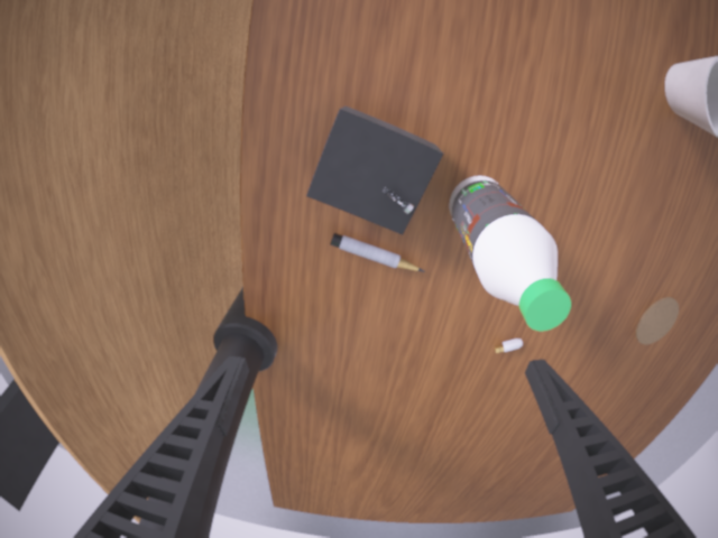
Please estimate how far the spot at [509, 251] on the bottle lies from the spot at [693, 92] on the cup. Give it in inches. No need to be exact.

~11 in

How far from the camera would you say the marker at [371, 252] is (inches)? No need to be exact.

~14 in

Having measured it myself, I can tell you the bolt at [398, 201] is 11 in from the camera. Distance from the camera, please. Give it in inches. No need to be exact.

11 in

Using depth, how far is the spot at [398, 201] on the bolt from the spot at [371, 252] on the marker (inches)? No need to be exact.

~3 in

